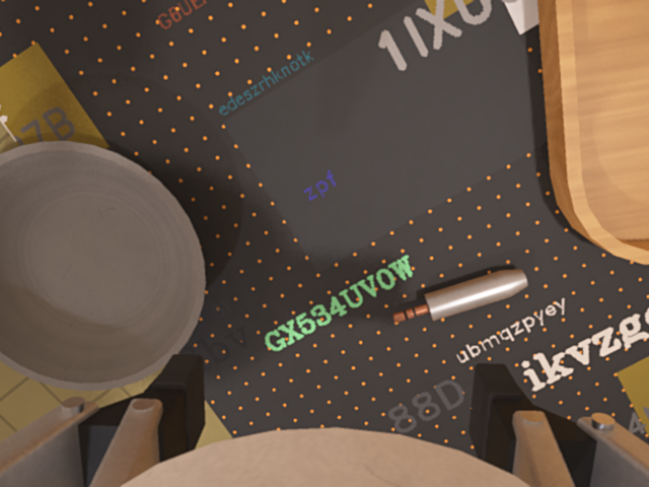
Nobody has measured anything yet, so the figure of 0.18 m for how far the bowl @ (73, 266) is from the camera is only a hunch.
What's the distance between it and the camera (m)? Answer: About 0.212 m
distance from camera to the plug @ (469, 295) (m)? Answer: About 0.206 m
